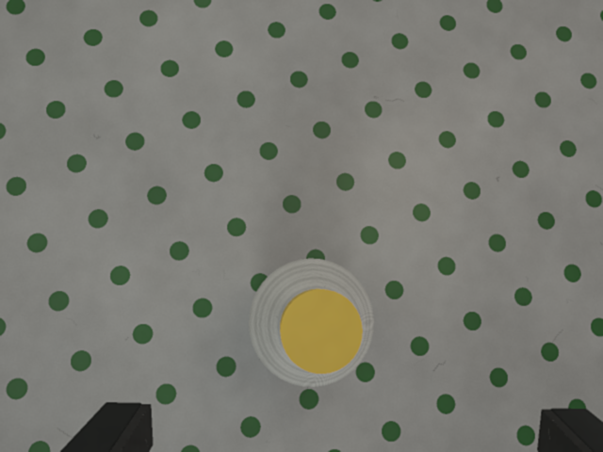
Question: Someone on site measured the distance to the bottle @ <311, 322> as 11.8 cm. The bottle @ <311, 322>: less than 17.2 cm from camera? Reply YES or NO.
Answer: YES.

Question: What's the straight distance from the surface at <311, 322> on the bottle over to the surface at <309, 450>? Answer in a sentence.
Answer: I get 11.8 cm.

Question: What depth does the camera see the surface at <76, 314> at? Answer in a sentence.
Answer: It's 20.4 cm away.

